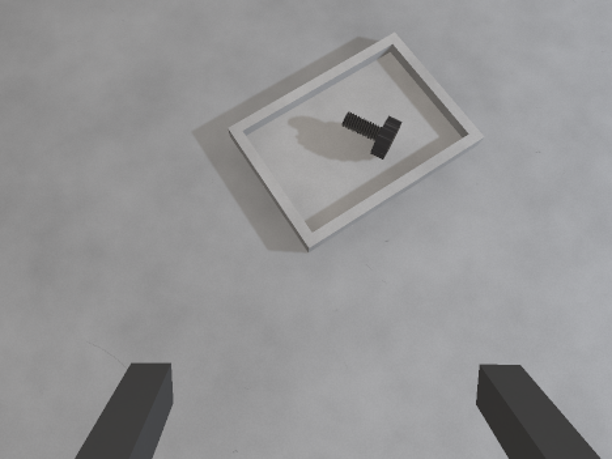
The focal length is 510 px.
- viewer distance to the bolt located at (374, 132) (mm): 291
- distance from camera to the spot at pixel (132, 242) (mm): 288
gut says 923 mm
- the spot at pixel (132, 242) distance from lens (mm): 288
